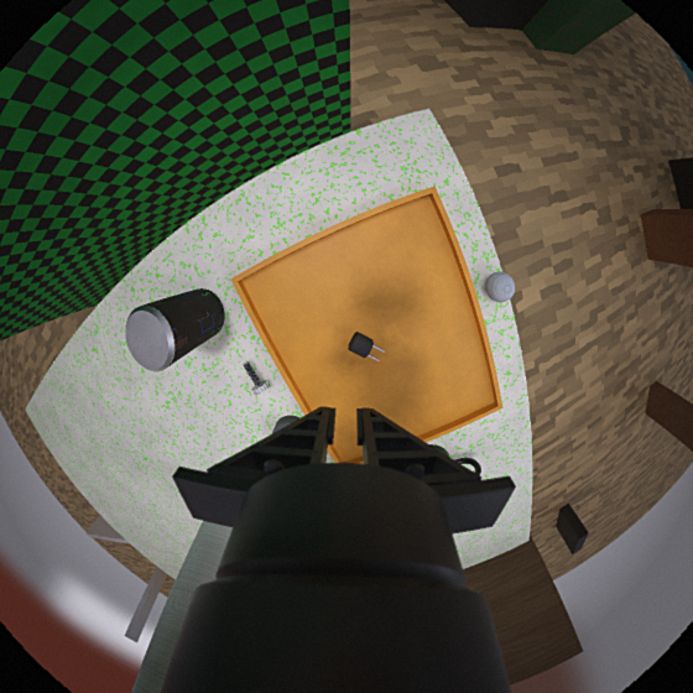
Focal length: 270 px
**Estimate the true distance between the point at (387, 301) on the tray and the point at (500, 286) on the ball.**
~13.4 centimeters

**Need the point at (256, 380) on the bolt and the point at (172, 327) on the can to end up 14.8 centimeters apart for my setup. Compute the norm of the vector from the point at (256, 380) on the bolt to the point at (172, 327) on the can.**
~14.5 centimeters

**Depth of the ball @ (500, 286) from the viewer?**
~27.4 centimeters

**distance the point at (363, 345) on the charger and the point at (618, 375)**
~168.9 centimeters

